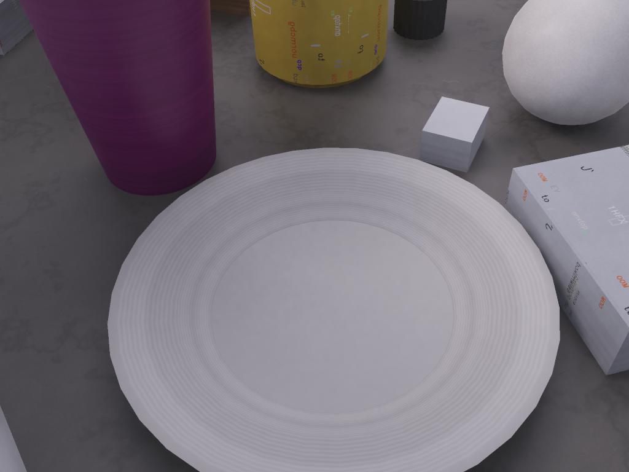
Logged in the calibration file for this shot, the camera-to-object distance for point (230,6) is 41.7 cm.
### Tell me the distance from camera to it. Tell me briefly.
I'll go with the given 41.7 cm.

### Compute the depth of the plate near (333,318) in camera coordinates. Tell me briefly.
24.5 cm.

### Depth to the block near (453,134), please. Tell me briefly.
The camera is 29.8 cm from the block near (453,134).

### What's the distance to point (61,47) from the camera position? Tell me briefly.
Depth: 24.4 cm.

